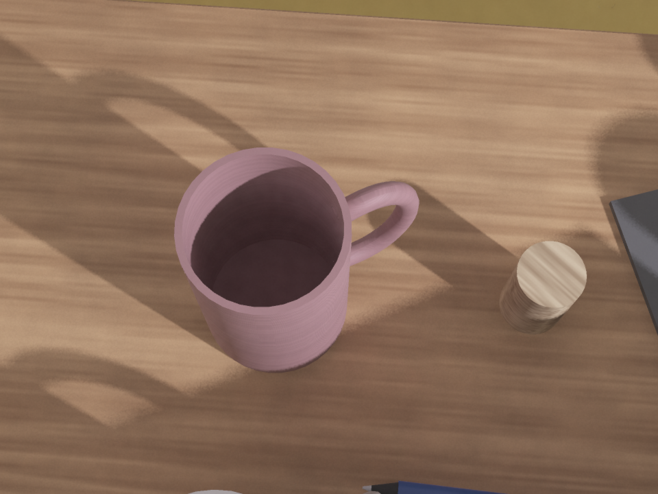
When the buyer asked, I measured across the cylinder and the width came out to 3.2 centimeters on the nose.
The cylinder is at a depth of 49.7 centimeters.
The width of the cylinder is 3.2 centimeters.
